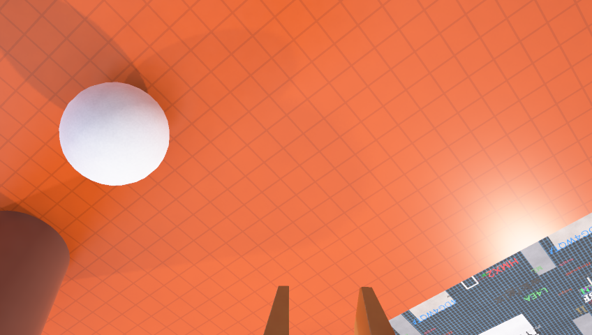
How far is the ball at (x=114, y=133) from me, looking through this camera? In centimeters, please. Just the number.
16.4

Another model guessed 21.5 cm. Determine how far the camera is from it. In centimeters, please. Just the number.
16.4

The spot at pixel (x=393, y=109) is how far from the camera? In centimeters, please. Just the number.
19.9

